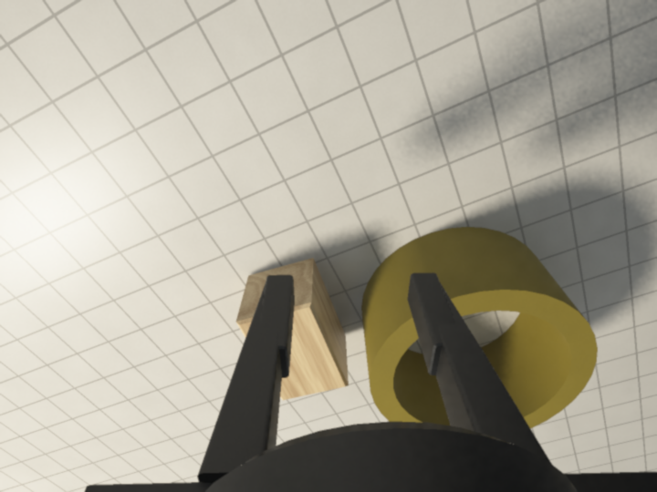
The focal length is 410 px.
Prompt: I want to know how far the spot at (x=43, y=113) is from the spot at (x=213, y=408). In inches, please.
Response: 7.5 inches

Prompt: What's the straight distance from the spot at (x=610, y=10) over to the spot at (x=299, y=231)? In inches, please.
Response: 5.8 inches

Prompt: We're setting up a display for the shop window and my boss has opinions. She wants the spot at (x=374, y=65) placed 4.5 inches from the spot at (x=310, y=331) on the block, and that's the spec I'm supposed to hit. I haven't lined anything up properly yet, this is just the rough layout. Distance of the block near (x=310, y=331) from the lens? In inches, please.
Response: 7.1 inches

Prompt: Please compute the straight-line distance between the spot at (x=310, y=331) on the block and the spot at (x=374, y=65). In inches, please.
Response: 4.4 inches

